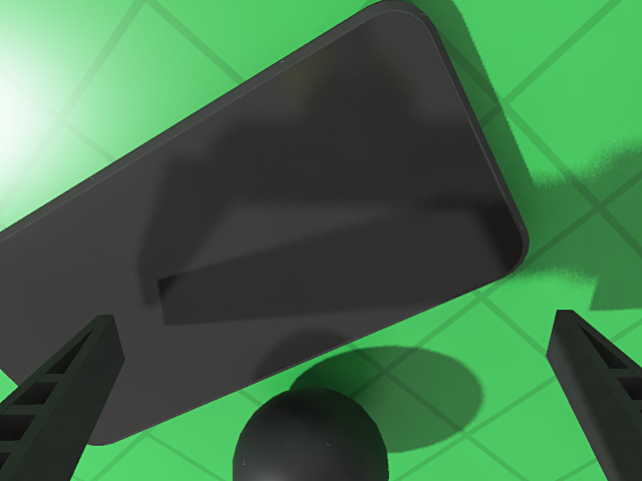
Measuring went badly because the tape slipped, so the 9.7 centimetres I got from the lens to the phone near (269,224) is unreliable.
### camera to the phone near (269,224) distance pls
12.7 centimetres.

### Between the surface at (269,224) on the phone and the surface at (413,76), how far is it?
4.7 centimetres.

